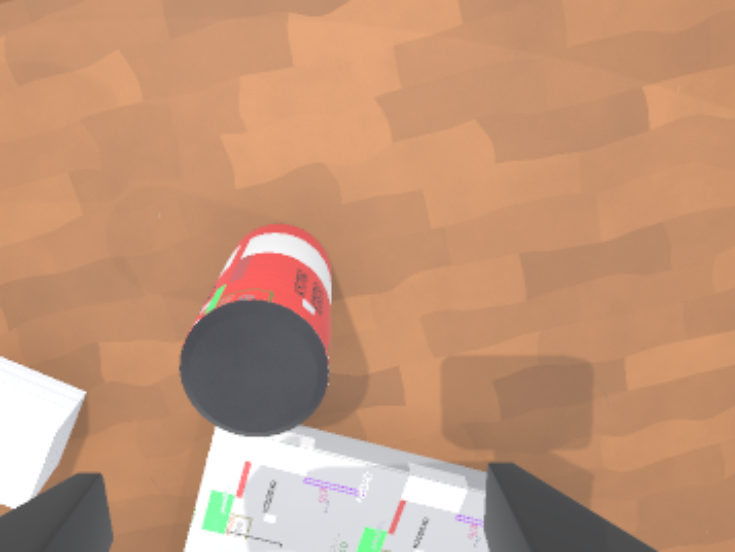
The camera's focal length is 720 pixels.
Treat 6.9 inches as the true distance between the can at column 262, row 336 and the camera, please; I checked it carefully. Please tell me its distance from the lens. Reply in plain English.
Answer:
It's 6.9 inches away.
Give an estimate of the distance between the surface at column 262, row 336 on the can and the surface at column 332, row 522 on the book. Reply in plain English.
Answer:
I get 5.4 inches.
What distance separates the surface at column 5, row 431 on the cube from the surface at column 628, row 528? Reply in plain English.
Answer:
I get 10.1 inches.
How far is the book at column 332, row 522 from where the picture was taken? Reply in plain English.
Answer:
The camera is 11.1 inches from the book at column 332, row 522.
